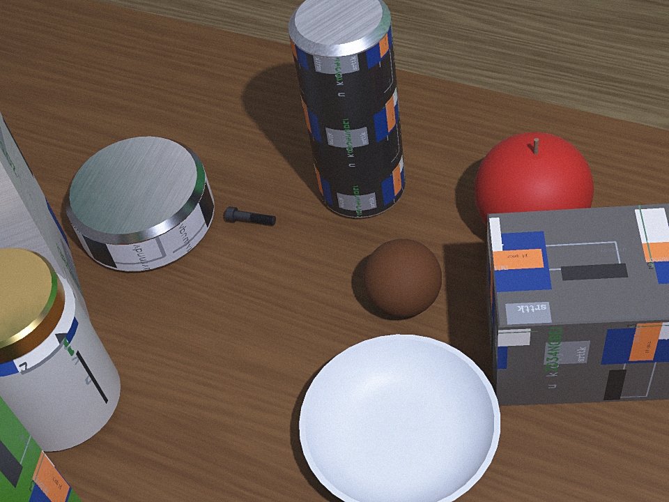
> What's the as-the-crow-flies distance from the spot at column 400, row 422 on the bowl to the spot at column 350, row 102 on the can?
approx. 16.7 cm
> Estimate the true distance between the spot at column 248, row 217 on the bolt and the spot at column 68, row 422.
approx. 16.7 cm
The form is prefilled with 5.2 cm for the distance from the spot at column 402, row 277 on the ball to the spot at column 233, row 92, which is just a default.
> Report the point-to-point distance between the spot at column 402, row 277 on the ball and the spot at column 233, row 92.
approx. 22.7 cm
